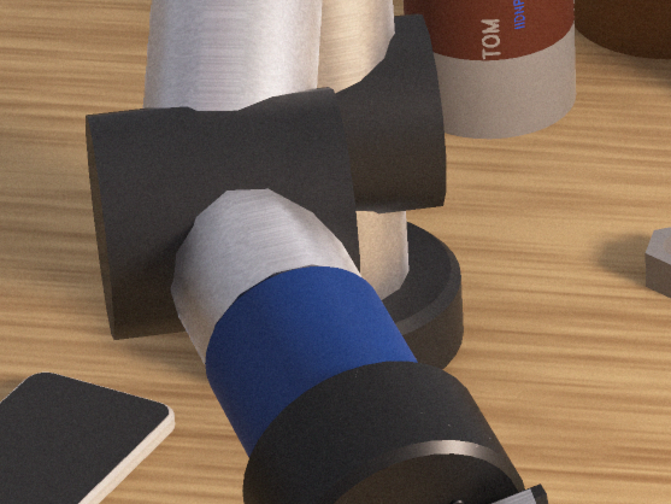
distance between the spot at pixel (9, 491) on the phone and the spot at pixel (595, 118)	0.37 m
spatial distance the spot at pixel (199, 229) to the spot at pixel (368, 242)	0.29 m
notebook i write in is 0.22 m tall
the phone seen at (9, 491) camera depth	1.74 m
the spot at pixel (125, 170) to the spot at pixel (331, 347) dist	0.11 m
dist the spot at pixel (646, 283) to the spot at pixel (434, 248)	0.1 m
